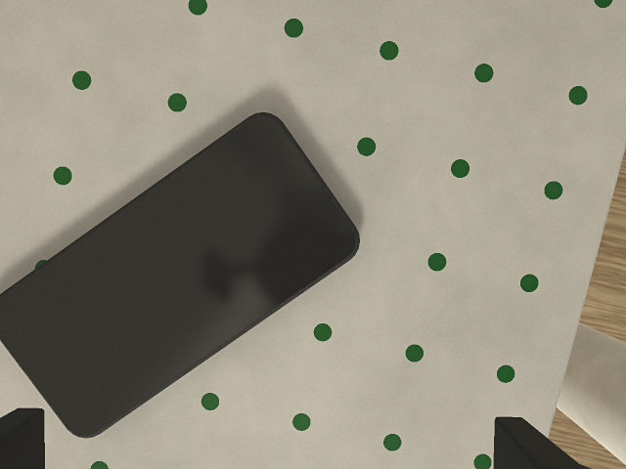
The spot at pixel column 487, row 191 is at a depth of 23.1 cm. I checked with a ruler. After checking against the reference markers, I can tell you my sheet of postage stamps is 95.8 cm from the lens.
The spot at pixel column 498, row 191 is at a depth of 23.1 cm.
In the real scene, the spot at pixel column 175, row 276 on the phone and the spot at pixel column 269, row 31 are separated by 11.8 cm, point to point.
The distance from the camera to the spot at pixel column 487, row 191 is 23.1 cm.
